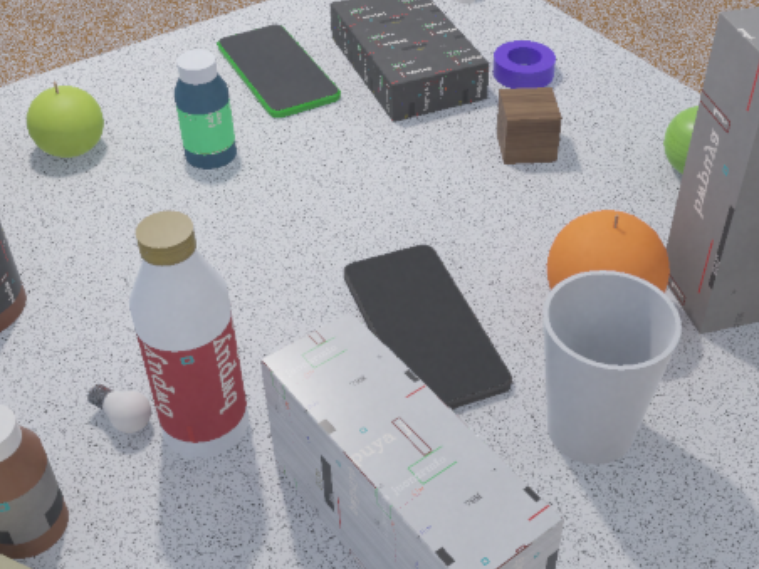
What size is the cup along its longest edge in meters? 0.115 meters
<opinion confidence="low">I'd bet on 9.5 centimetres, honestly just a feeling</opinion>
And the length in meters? 0.115 meters
